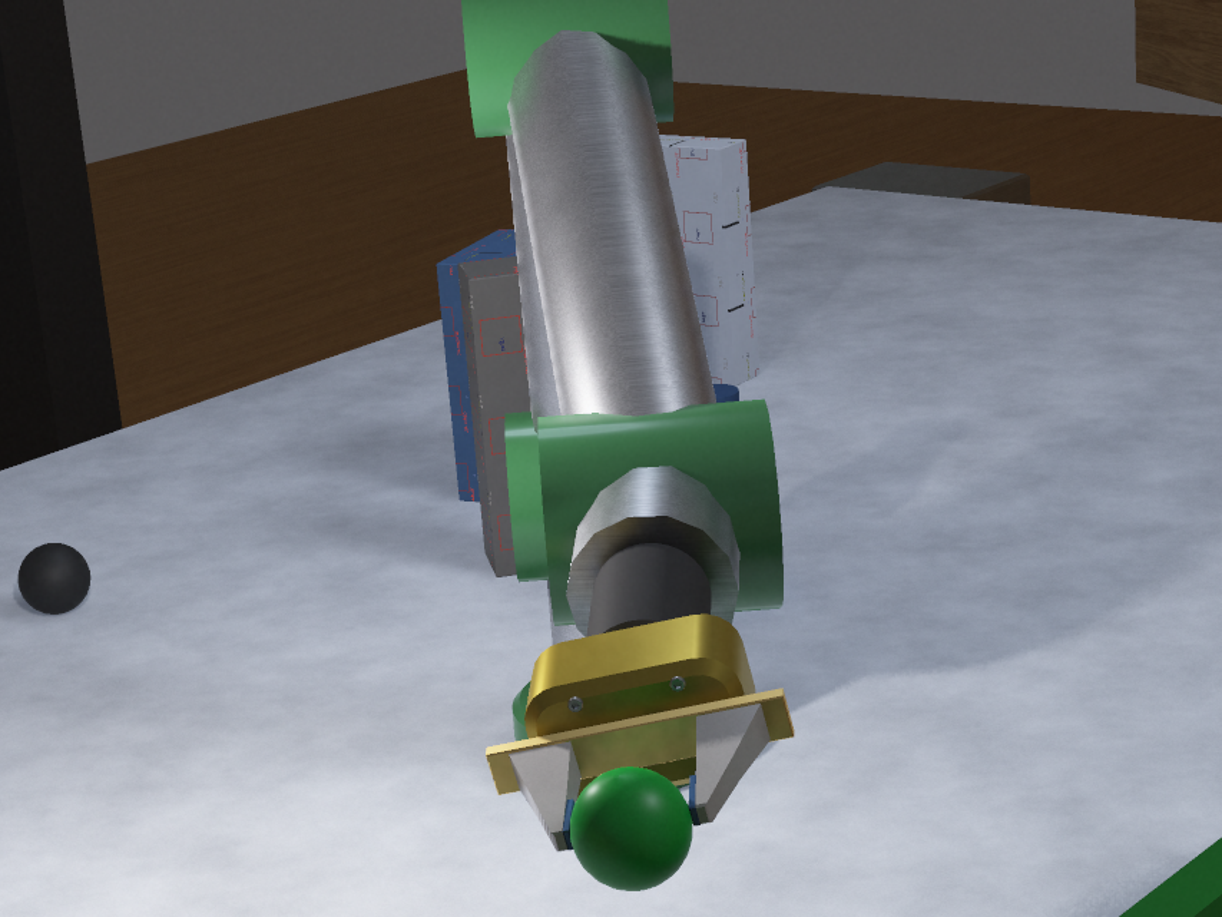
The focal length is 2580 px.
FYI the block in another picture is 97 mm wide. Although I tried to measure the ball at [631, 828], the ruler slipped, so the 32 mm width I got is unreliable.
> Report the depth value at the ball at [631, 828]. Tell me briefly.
About 766 mm from the camera.
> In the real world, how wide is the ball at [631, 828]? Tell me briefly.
Close to 36 mm.
